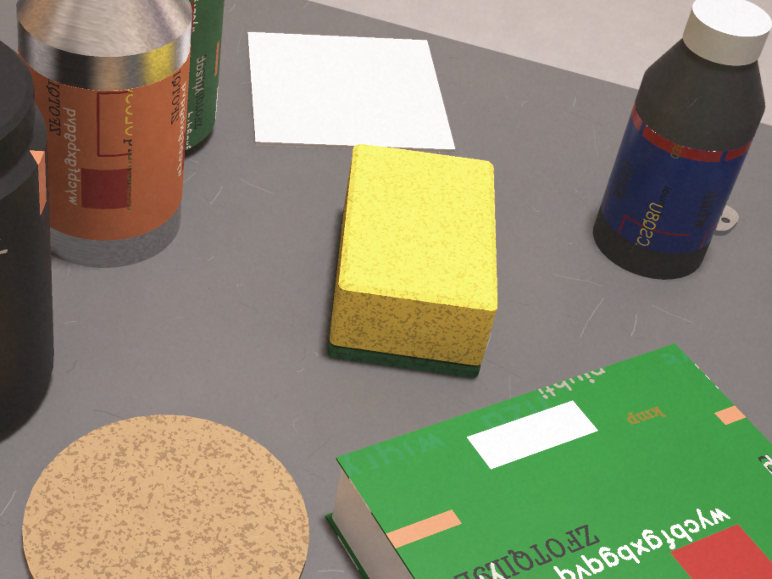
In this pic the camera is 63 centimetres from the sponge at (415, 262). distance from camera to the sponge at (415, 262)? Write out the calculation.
Distance = 63.0 cm (your figure)
No estimate is needed, so the answer is 63.0 cm.
